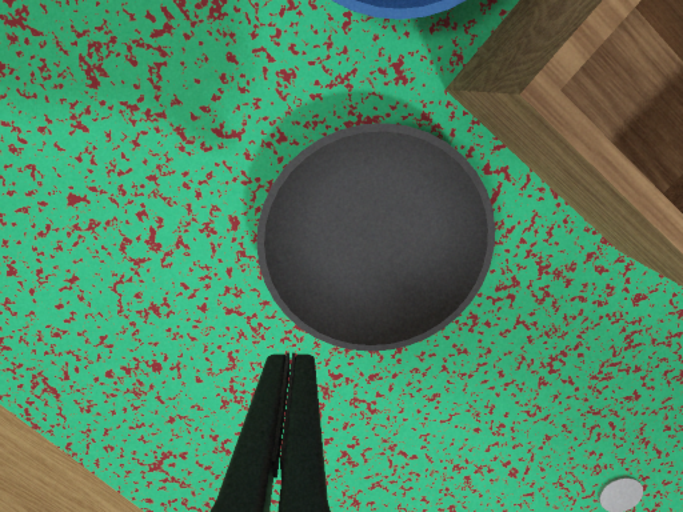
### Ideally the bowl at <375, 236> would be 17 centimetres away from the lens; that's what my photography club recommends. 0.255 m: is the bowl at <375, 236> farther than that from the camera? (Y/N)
N

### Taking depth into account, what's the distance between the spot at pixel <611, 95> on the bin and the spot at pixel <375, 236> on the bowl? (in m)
roughly 0.113 m

